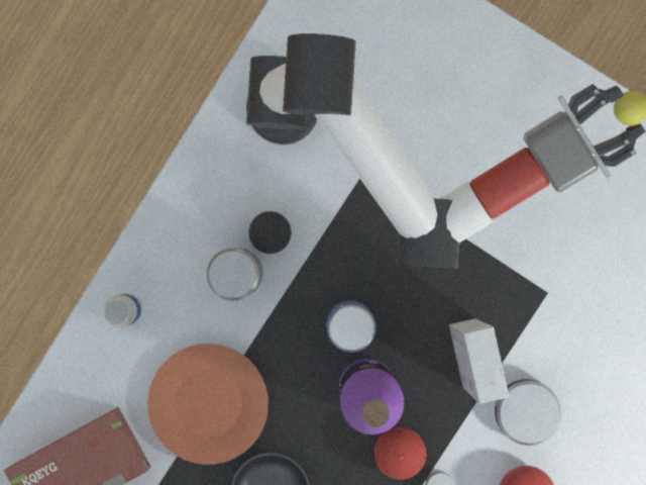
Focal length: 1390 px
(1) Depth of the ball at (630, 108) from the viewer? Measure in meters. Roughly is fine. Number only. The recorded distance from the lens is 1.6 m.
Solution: 1.6
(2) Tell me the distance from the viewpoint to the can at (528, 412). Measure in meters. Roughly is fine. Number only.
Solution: 1.9
